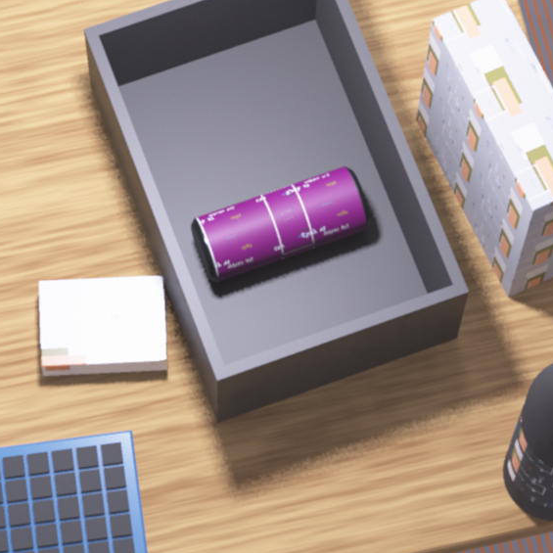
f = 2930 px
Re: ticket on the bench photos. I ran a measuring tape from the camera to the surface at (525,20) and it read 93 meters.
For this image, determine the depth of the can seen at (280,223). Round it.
~2.3 meters
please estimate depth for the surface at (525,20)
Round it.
93 meters can't be right. It looks like about 3.4 meters.
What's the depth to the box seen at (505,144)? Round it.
~2.1 meters
